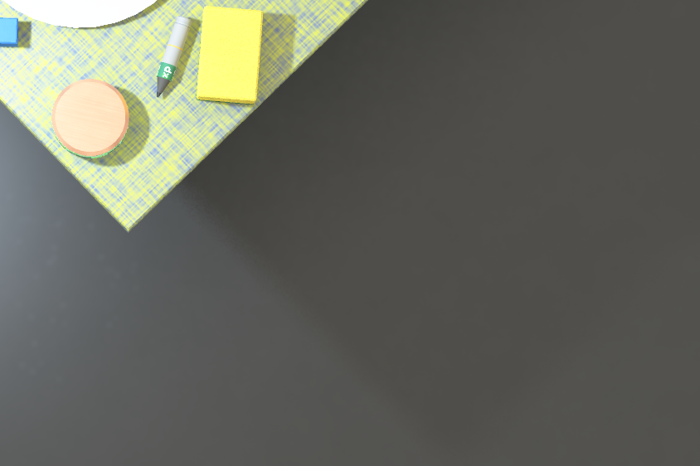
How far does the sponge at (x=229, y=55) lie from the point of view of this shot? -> 3.08 m.
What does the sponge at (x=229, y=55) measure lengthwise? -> 0.1 m.
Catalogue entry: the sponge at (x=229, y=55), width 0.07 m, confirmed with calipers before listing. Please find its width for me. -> 0.07 m.
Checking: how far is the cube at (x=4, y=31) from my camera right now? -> 3.35 m.
